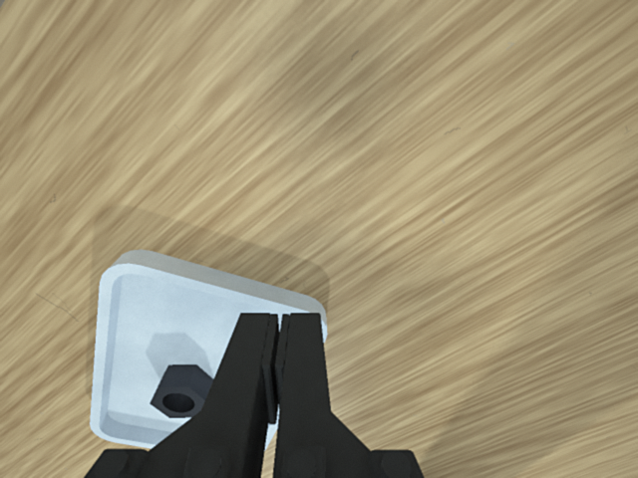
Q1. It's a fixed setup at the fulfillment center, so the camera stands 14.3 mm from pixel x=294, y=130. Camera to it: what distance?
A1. Roughly 14.3 cm. The 14.3 mm figure must have the wrong number or unit.

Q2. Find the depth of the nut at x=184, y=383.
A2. That's 19.8 cm.

